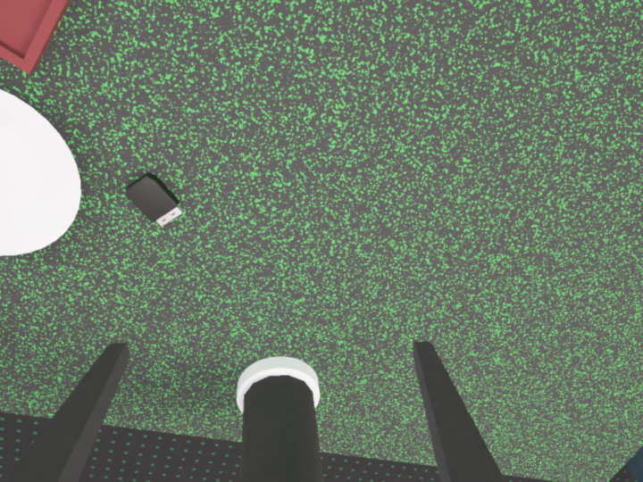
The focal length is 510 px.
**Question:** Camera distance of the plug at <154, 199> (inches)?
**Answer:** 16.7

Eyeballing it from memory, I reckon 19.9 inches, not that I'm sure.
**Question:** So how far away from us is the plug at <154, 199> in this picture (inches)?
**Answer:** 16.7

